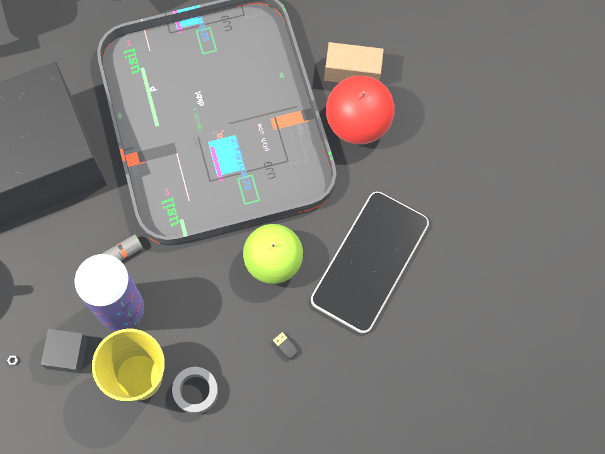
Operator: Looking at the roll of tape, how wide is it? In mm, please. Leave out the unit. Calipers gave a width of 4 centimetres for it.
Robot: 40
